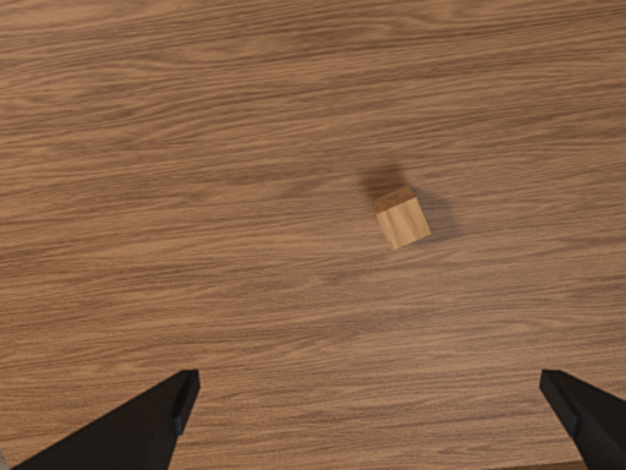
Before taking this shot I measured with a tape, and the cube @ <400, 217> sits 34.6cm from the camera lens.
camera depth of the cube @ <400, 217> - 34.6cm.
